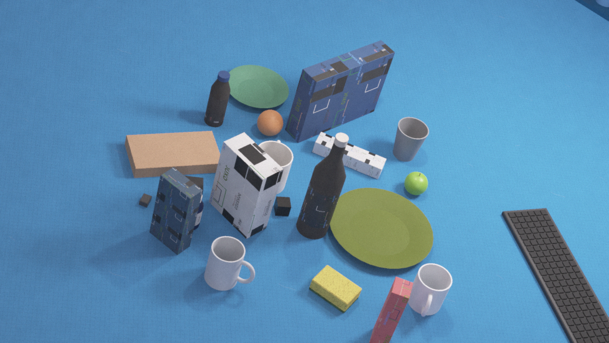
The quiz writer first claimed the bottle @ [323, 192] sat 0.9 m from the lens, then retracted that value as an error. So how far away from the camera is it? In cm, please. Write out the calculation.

Actual size: about 7.5 cm
Opposite edges: (310, 180), (341, 190)
Apparent size = sqrt((341 - 310)^2 + (190 - 180)^2) = 33 px
Focal length: about 1150 px
Depth = focal length * actual size / apparent size = 1150 * 7.5 / 33 = 261.4 cm
